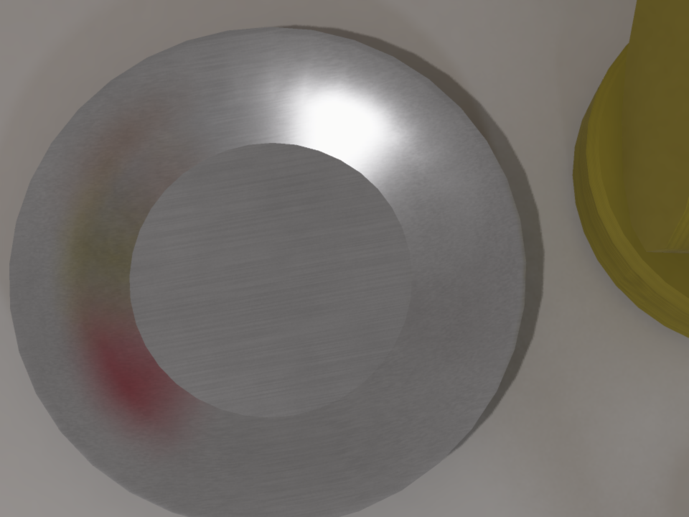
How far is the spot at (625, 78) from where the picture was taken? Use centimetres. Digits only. 44.8
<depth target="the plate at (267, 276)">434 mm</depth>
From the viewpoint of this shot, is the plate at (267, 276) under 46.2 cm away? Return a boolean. True
